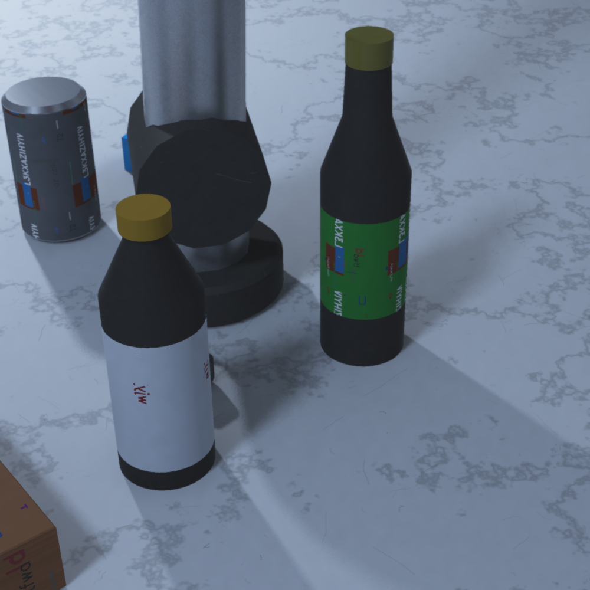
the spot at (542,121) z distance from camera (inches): 44.6
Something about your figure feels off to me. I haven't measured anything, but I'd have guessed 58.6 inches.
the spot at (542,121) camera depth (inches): 44.6
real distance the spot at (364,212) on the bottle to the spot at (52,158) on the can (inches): 11.5
